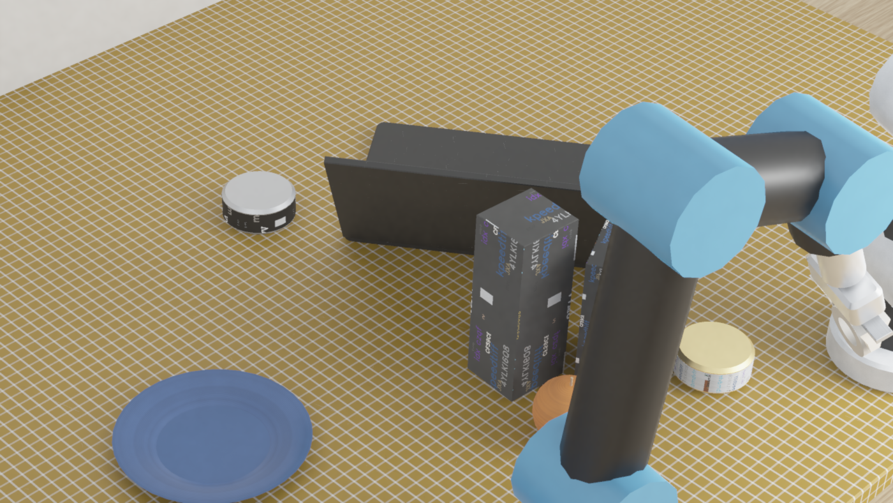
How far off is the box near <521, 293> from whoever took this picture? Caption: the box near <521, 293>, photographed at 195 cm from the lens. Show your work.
Distance = 195.0 cm (as stated)
So the depth is 195.0 cm.
